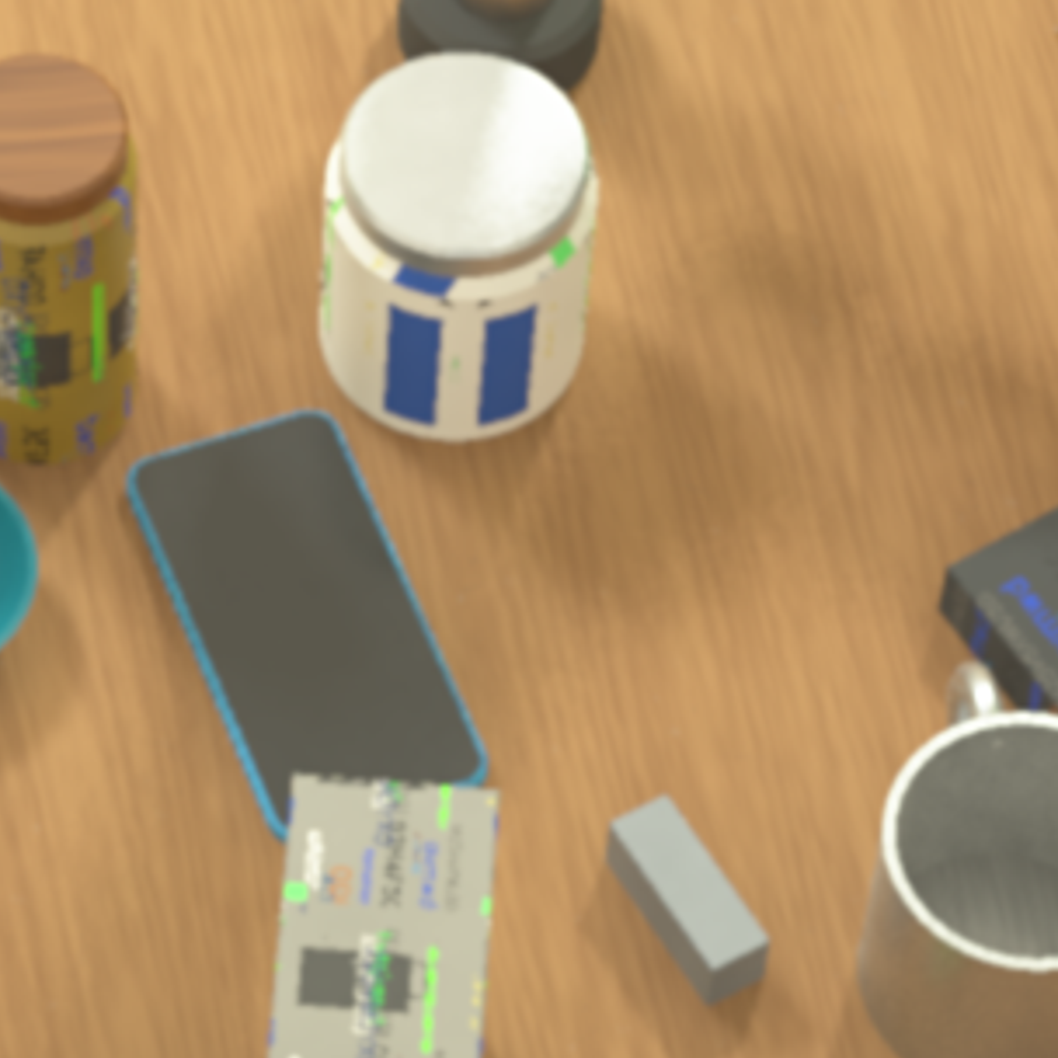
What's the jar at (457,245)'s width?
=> roughly 0.08 metres
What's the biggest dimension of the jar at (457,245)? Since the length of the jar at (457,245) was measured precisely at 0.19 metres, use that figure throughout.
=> 0.19 metres.
